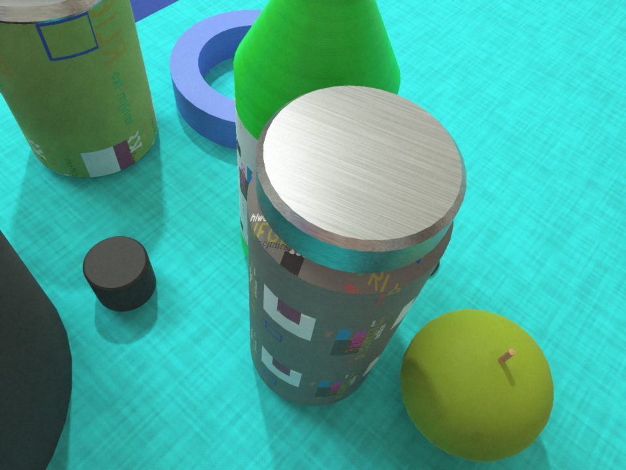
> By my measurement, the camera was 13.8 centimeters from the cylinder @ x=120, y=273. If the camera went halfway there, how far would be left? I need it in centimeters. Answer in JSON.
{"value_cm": 6.9}
